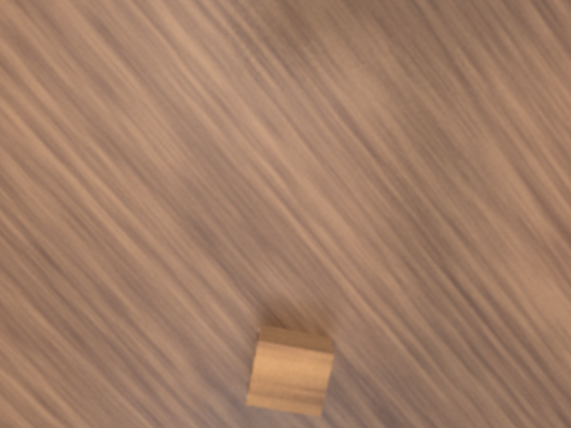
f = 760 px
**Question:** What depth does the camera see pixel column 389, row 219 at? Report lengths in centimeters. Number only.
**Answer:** 25

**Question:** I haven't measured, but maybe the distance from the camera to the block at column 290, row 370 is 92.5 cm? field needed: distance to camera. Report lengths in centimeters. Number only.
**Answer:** 24.8

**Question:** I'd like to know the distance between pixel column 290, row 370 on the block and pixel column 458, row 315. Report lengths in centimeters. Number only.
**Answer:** 6

